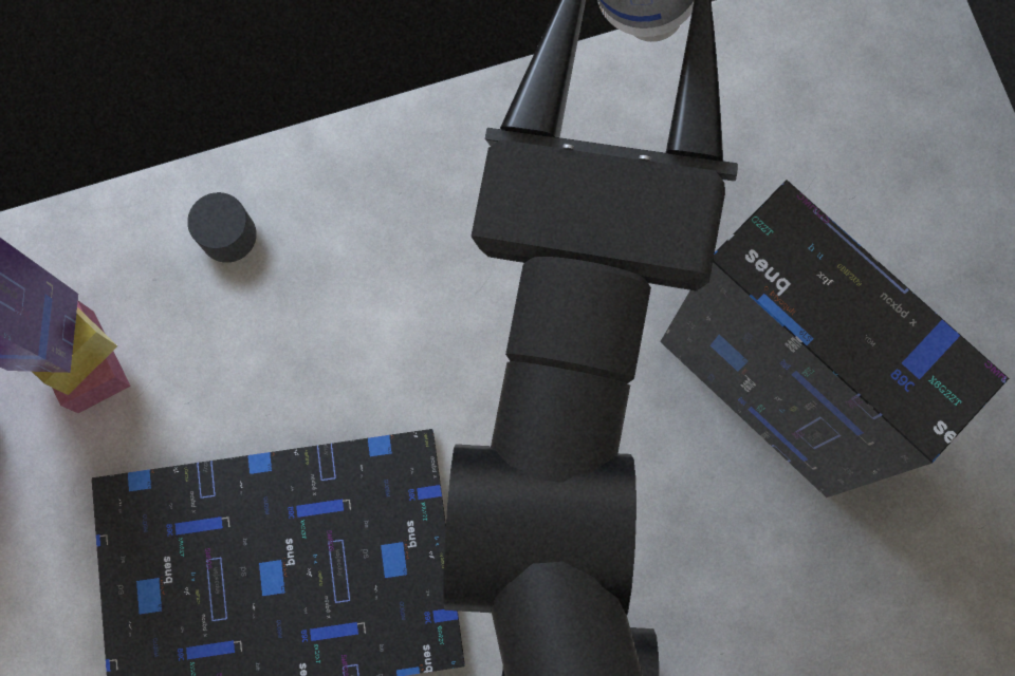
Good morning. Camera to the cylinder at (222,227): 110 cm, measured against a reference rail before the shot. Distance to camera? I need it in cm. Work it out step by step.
Depth = 110.0 cm (your figure)
Answer: 110.0 cm
